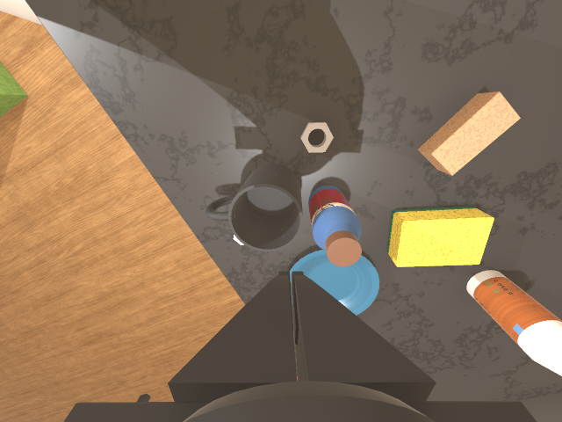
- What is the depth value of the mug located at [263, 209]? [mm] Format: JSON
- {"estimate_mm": 314}
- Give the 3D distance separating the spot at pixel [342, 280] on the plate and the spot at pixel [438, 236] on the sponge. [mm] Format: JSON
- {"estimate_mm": 146}
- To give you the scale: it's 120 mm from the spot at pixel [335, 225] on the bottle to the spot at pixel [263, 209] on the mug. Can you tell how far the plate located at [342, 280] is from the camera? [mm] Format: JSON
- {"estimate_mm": 341}
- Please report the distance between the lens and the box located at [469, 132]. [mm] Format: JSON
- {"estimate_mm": 227}
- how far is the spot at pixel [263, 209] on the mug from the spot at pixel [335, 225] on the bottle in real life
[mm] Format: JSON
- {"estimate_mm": 120}
